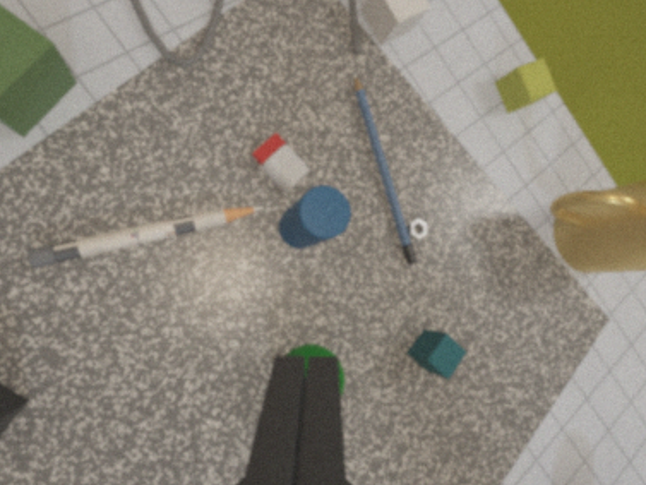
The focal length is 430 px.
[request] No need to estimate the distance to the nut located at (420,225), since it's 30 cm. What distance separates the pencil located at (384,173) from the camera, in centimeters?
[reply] Approximately 29 cm
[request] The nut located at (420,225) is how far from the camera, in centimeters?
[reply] 30 cm
